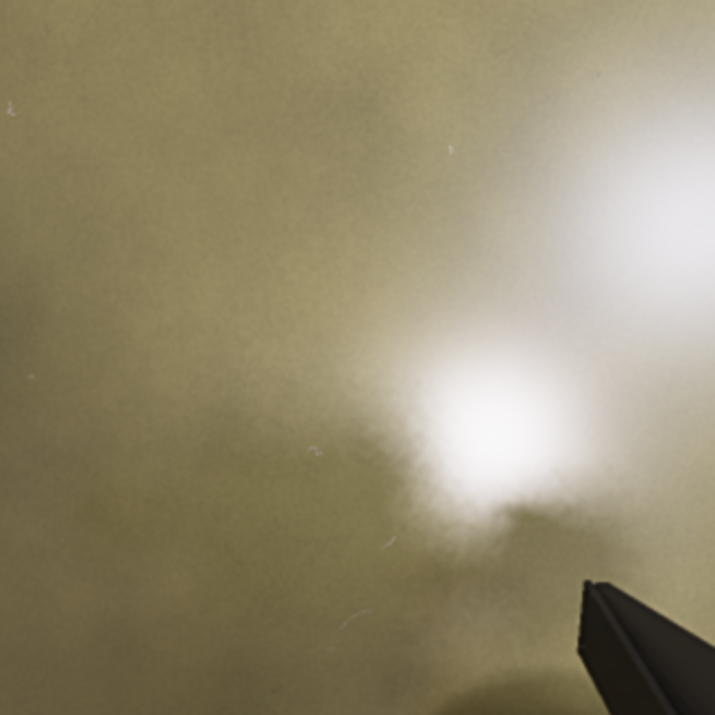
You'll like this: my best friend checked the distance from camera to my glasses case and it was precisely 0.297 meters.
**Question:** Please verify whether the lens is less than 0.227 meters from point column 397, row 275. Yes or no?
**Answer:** yes

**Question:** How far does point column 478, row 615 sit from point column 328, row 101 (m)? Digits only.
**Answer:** 0.101

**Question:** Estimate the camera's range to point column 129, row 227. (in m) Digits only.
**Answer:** 0.155

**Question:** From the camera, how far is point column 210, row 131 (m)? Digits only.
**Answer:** 0.154

